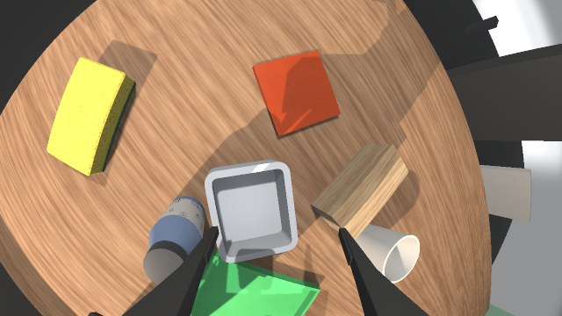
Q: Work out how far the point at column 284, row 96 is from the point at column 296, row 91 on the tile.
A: roughly 17 mm
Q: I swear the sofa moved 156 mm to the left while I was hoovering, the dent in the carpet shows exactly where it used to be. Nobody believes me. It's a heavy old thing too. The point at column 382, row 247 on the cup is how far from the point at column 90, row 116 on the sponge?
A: roughly 354 mm
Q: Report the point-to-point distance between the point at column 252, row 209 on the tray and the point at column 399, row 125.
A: roughly 254 mm
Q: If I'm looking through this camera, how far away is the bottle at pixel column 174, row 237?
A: roughly 135 mm
